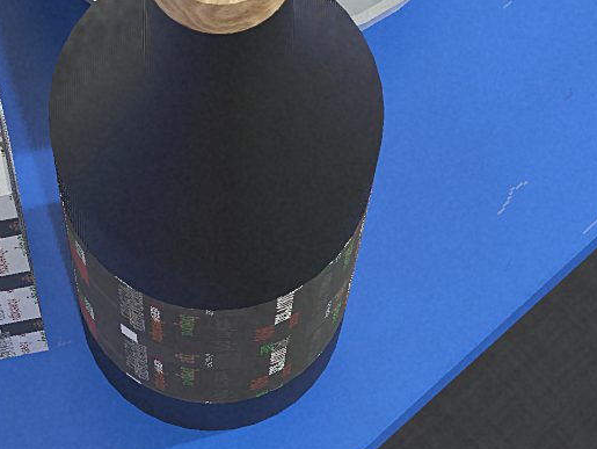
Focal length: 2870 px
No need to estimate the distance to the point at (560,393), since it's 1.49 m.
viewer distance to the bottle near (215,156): 0.61 m
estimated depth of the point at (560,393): 1.49 m
